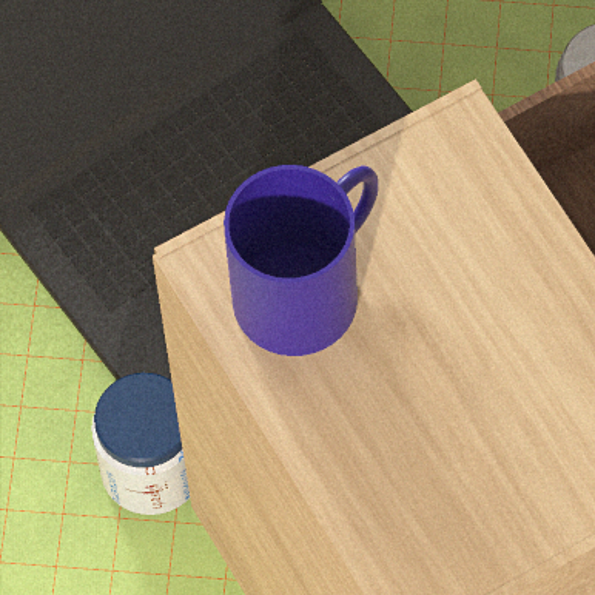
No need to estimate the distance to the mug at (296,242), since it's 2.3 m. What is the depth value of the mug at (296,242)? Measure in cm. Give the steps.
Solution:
Distance = 230.0 cm (your figure)
No estimate is needed, so the answer is 230.0 cm.
